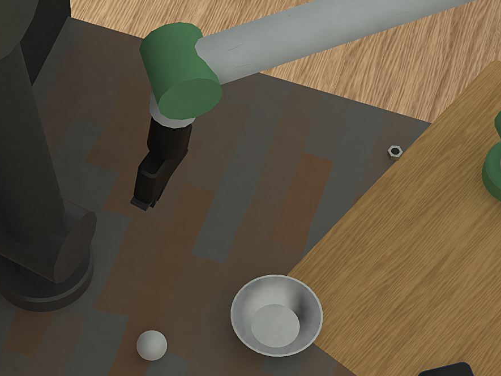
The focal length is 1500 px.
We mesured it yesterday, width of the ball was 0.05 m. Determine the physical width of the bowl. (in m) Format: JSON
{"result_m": 0.16}
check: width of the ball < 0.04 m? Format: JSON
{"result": false}
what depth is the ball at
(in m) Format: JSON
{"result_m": 2.53}
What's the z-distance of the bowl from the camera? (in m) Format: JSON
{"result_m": 2.64}
